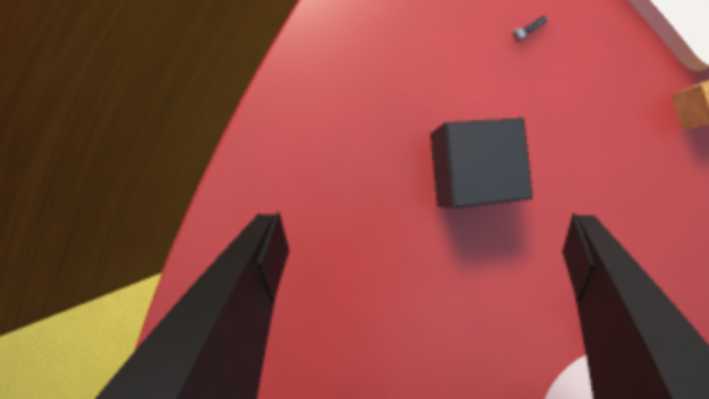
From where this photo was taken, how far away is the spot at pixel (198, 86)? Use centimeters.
Depth: 47.7 centimeters.
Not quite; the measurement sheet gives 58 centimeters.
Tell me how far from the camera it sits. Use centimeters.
That's 58 centimeters.
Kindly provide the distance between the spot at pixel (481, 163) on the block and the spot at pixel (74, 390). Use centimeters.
It comes to 148.3 centimeters.
